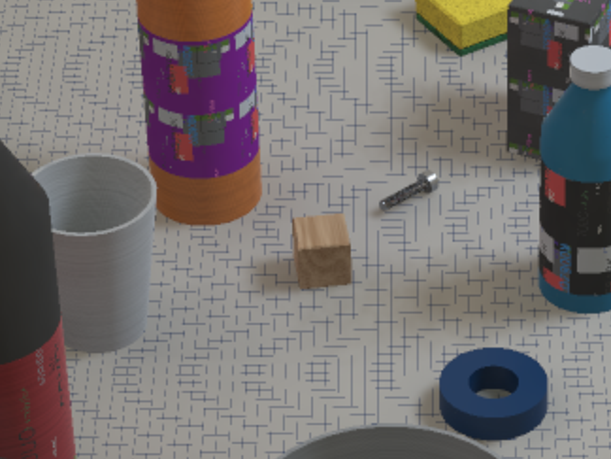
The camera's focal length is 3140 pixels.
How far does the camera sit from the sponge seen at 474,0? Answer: 2.29 meters.
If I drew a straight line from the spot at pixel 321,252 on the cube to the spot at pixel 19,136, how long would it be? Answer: 0.28 meters.
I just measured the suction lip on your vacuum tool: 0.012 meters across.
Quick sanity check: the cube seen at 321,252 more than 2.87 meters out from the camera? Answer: Nope.
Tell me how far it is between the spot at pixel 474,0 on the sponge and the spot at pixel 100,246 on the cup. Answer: 0.45 meters.
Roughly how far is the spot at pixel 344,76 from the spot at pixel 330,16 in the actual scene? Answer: 0.08 meters.
